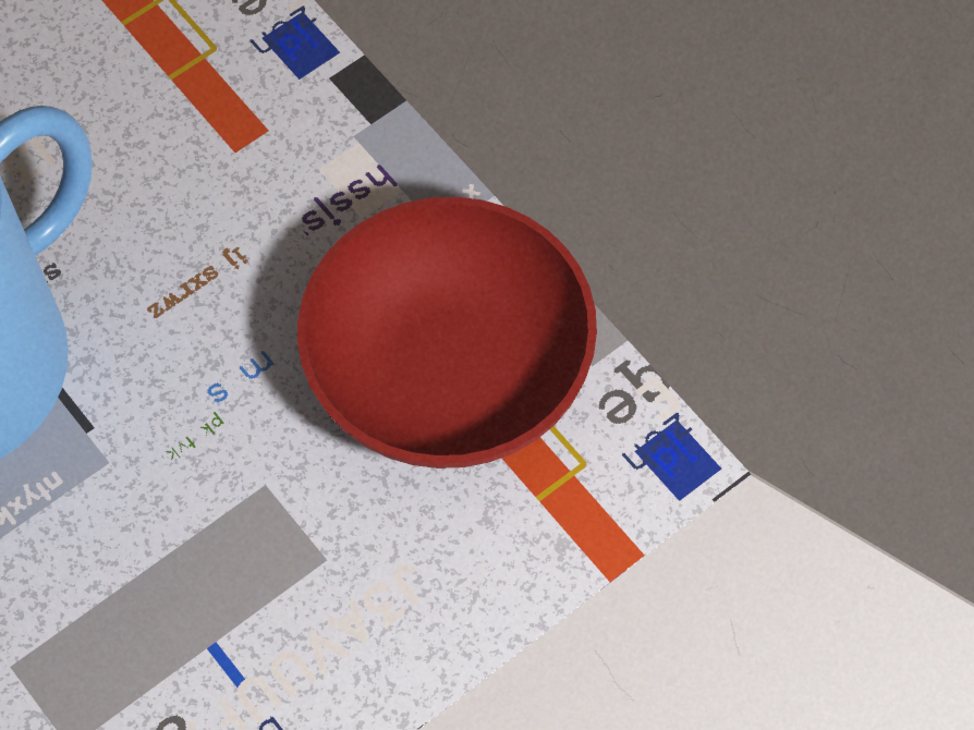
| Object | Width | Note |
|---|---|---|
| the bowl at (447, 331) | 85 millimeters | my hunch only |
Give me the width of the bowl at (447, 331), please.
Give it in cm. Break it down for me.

Depth ≈ 73.9 cm
Opposite edges: (297, 332), (596, 332)
Apparent size = 596 - 297 = 299 px
Focal length ≈ 2170 px
Actual size = depth * apparent size / focal length = 73.9 * 299 / 2170 = 10.2 cm
